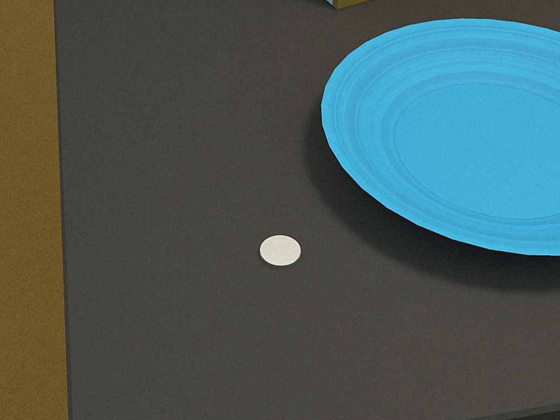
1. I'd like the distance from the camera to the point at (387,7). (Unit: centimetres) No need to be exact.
53 centimeters
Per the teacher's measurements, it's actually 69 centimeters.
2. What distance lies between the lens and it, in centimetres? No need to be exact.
69 centimeters
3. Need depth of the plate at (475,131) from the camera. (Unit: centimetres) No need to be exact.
57 centimeters
